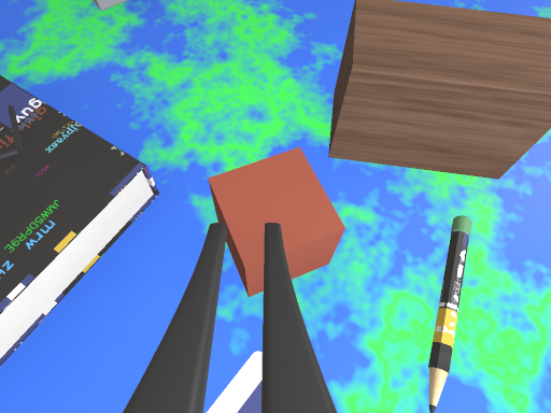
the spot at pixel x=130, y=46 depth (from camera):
26.8 cm.
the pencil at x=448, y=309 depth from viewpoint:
18.2 cm.
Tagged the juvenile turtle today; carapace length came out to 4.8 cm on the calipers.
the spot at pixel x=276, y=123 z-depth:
24.1 cm.
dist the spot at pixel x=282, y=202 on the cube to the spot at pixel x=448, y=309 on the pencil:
9.4 cm.
